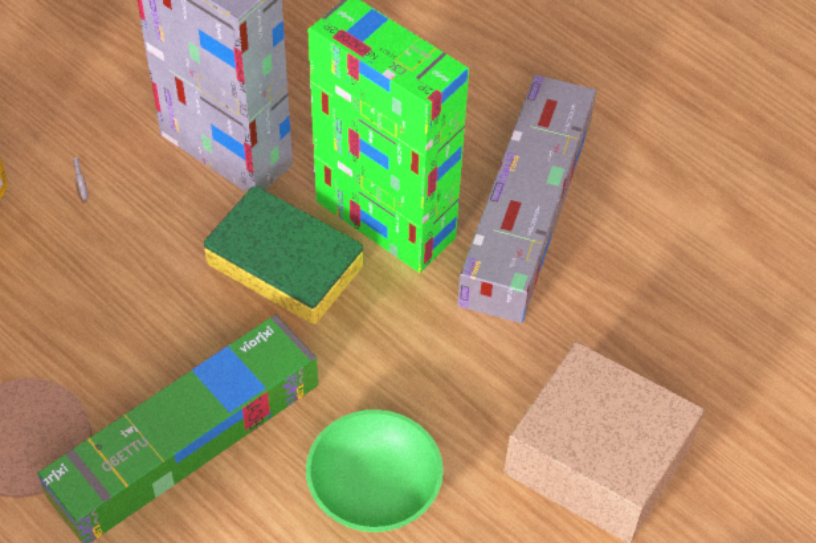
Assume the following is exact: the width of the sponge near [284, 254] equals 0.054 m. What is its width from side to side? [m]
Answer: 0.054 m
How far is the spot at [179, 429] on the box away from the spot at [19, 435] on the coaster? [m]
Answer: 0.096 m
